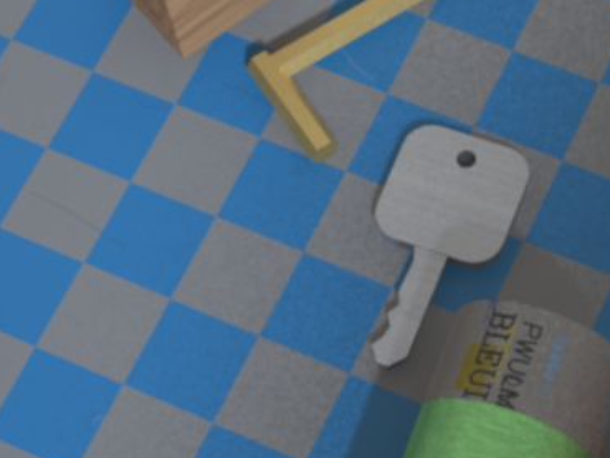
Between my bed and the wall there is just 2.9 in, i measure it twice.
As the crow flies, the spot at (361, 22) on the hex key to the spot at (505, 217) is 2.1 in.
